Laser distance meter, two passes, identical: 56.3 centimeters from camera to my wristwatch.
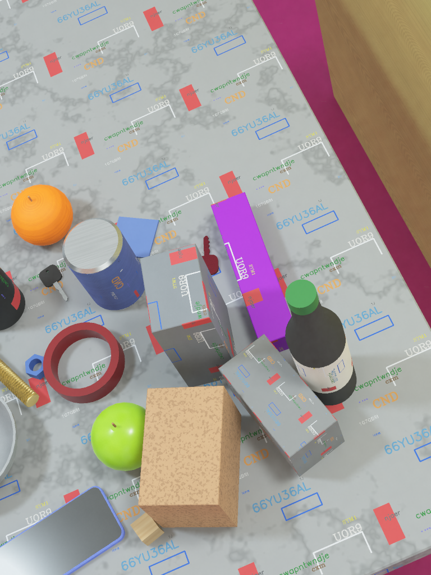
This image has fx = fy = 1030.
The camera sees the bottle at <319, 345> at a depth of 103.6 centimeters.
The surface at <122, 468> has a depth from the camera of 115.1 centimeters.
